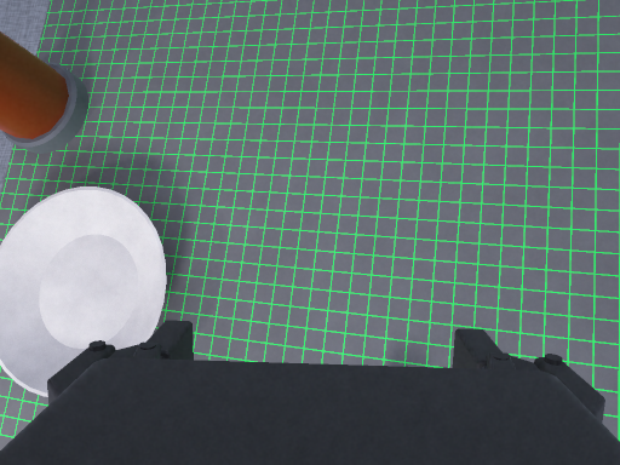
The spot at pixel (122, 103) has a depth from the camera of 0.48 m.
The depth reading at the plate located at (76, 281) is 0.44 m.
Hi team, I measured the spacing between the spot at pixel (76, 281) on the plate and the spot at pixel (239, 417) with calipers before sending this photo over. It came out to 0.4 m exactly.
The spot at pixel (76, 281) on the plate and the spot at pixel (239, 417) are 0.4 m apart.
